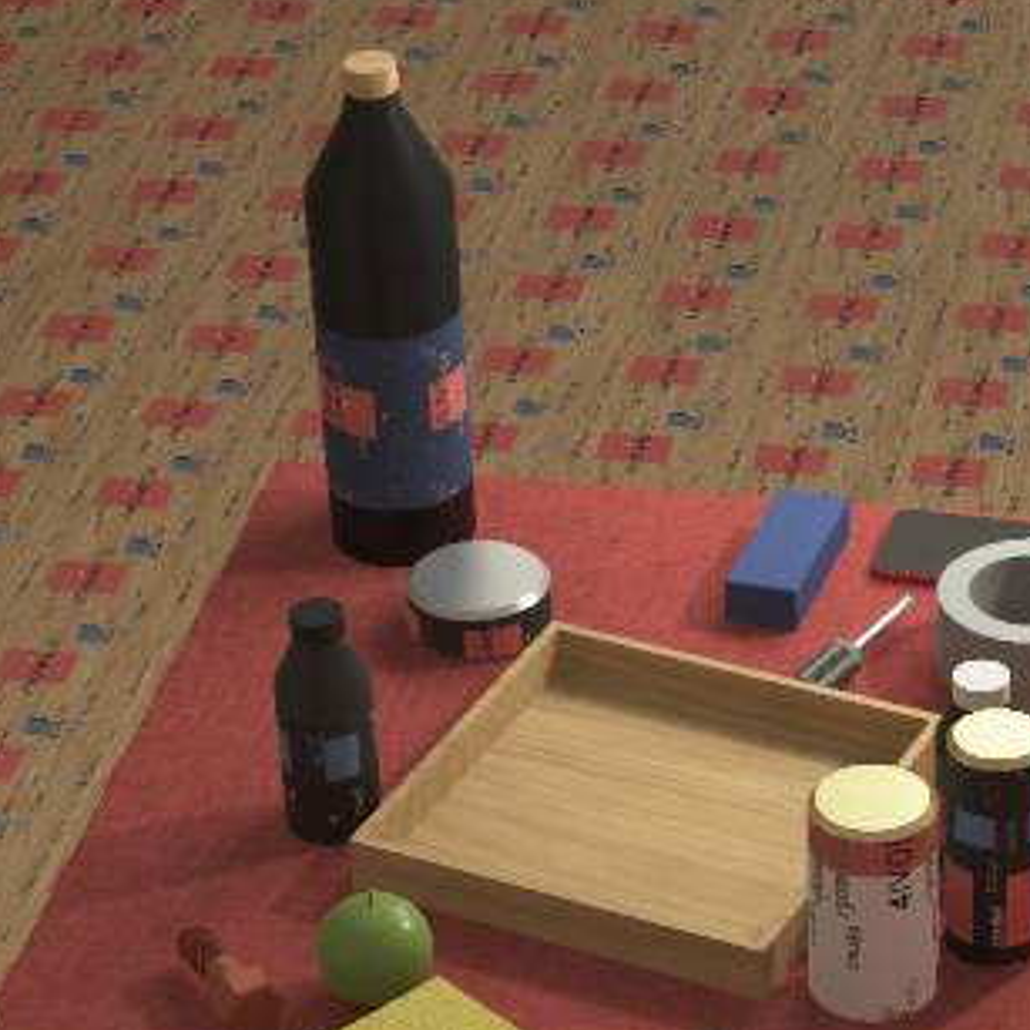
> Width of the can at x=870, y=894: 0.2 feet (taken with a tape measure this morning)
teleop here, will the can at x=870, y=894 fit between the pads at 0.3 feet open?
yes
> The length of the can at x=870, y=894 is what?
0.4 feet
